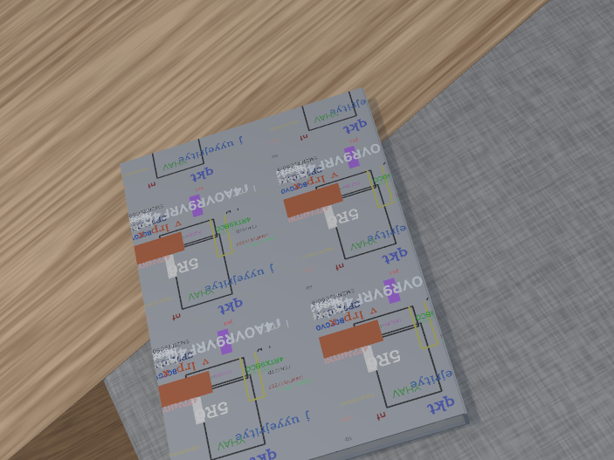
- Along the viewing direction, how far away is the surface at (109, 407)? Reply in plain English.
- The distance from the camera to the surface at (109, 407) is 165 centimeters.
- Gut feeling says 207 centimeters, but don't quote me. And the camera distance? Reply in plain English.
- Measured from the camera, the surface at (109, 407) is 165 centimeters away.
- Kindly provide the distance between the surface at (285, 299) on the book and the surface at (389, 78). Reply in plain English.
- The distance from the surface at (285, 299) on the book to the surface at (389, 78) is 15 centimeters.
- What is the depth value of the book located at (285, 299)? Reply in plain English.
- The distance between the lens and the book located at (285, 299) is 69 centimeters.
